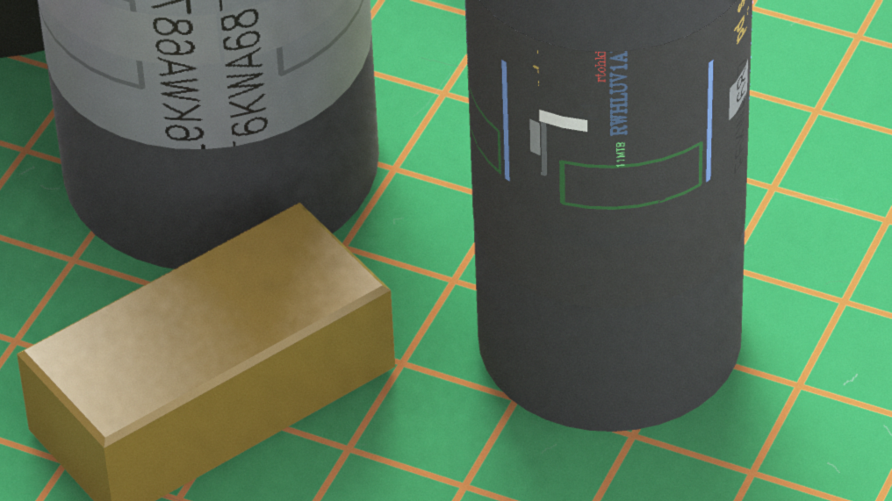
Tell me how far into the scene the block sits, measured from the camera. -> 34.9 in
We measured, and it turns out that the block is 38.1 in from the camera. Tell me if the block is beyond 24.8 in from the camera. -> yep
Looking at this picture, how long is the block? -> 3.5 in
